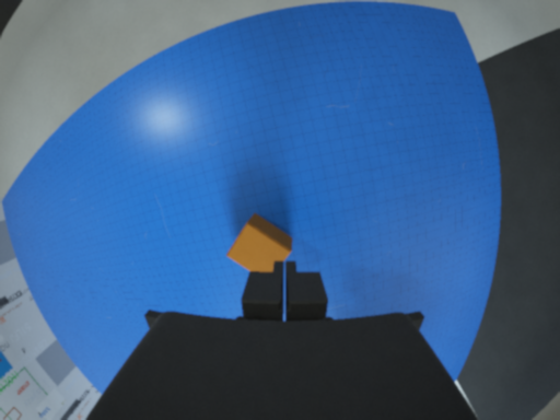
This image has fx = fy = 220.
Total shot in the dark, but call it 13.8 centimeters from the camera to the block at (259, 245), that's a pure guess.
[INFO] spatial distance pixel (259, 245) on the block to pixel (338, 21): 20.8 centimeters.
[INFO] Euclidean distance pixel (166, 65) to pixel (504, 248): 71.1 centimeters.
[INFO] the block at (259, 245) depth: 15.7 centimeters.
